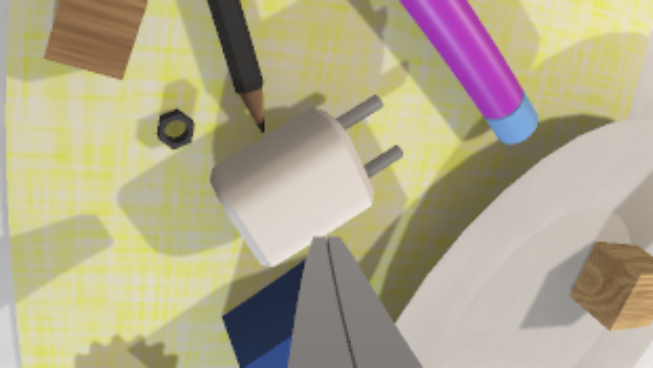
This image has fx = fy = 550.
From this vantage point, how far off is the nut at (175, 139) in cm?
15.2 centimetres

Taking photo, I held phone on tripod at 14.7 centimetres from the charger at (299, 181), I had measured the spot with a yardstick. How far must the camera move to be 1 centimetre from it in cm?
13.7 centimetres

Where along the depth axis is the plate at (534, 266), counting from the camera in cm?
23.9 centimetres

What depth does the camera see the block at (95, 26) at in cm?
11.4 centimetres

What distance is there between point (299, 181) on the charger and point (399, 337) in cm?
5.7 centimetres

